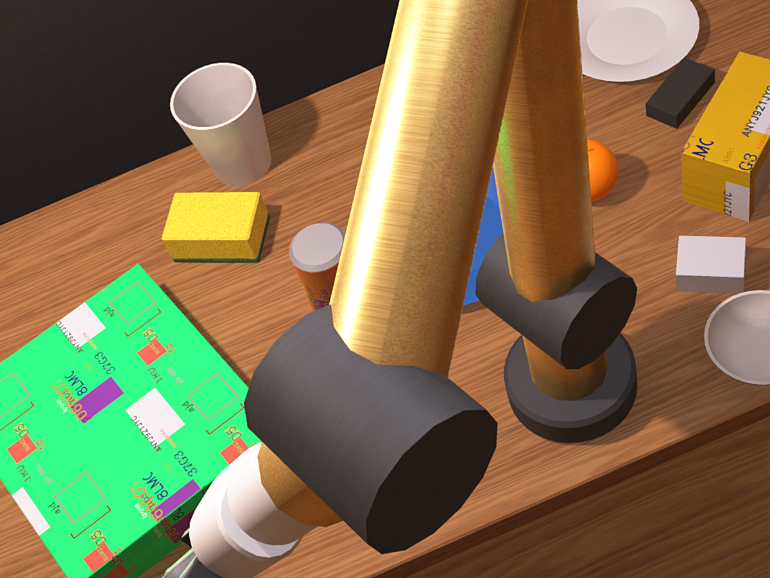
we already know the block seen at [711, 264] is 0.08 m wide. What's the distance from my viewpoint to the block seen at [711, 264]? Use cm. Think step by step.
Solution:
True span = 8.0 cm (your figure)
Endpoints: (677, 263), (744, 265)
Span in the image = sqrt((744 - 677)^2 + (265 - 263)^2) = 67 px
Focal length ≈ 1360 px
Distance from the camera = focal length * true span / span in the image = 1360 * 8.0 / 67 = 162.4 cm
